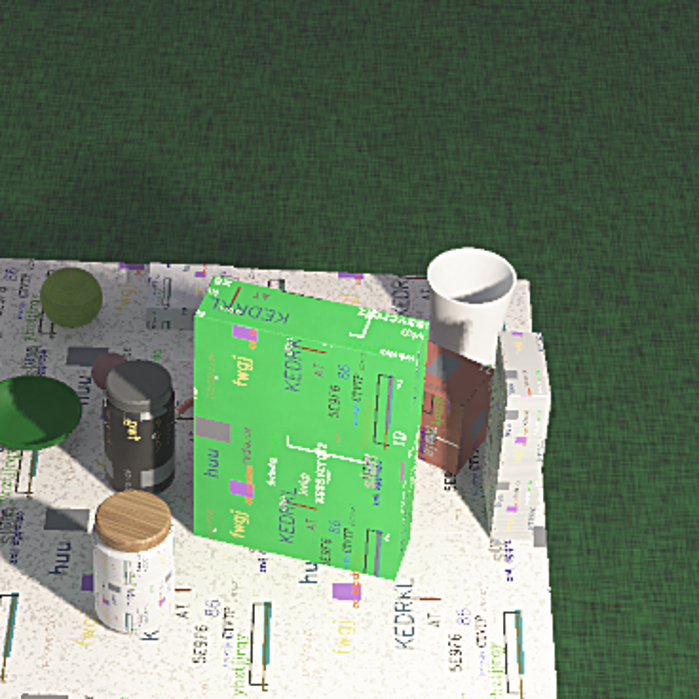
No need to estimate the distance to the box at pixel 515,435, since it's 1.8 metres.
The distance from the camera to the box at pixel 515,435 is 1.8 metres.
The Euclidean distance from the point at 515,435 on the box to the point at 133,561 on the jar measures 0.3 metres.
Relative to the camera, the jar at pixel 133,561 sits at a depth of 1.7 metres.
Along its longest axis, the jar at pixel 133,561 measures 0.1 metres.
